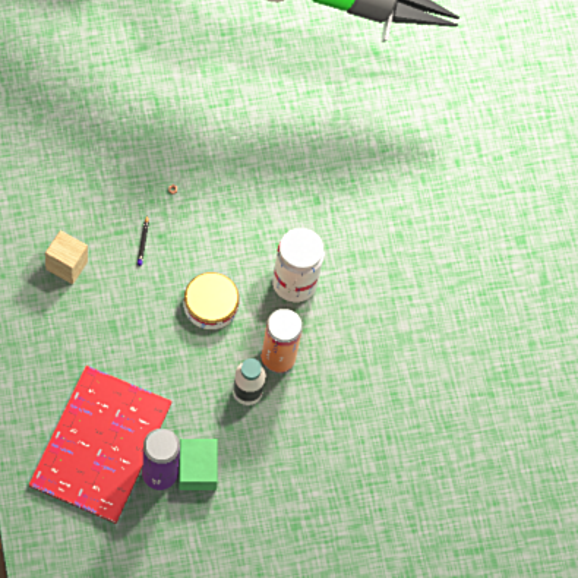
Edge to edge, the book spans 0.14 metres.
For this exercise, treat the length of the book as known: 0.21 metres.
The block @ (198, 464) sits 3.27 metres from the camera.
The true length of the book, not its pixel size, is 0.21 metres.
